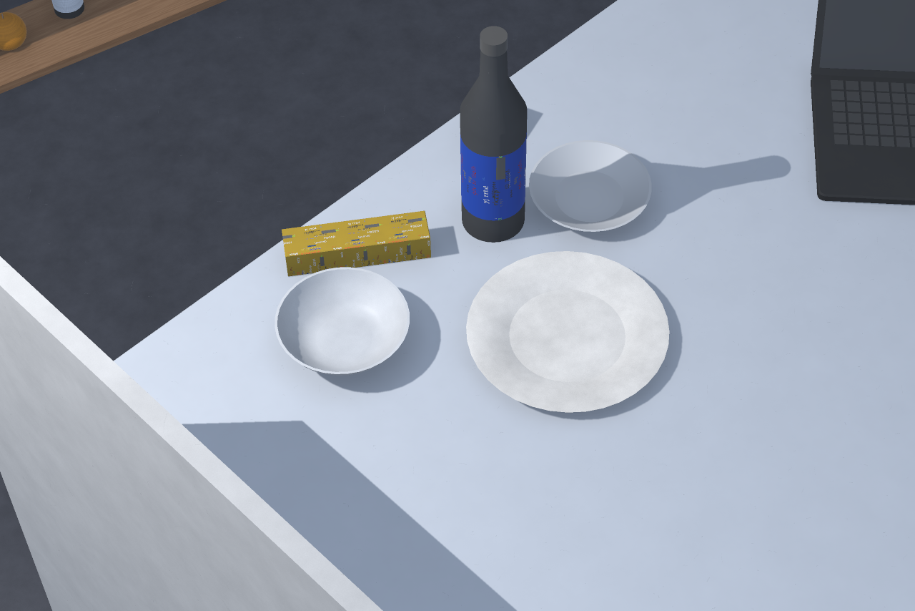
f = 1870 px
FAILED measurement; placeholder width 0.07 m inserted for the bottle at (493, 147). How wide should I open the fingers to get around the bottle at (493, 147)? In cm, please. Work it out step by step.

Distance from the camera ≈ 210.8 cm
Edge pixels: (460, 134), (526, 134)
Apparent size = 526 - 460 = 66 px
Real size = distance from the camera * apparent size / focal length = 210.8 * 66 / 1870 = 7.4 cm
